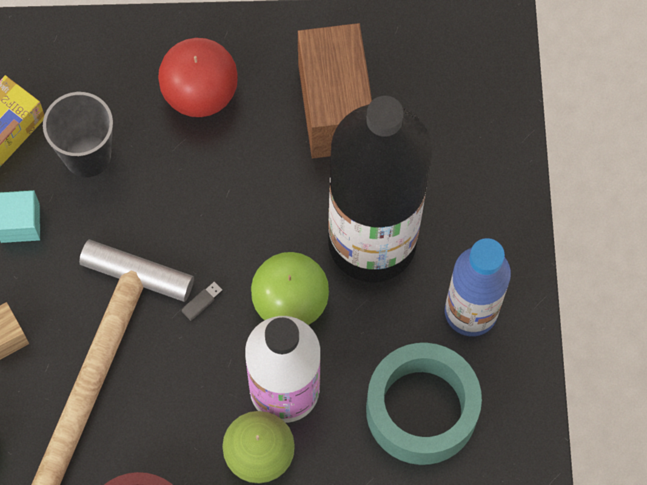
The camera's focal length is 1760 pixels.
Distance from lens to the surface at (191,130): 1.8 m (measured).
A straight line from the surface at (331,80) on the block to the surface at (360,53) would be 0.04 m long.
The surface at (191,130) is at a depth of 1.8 m.
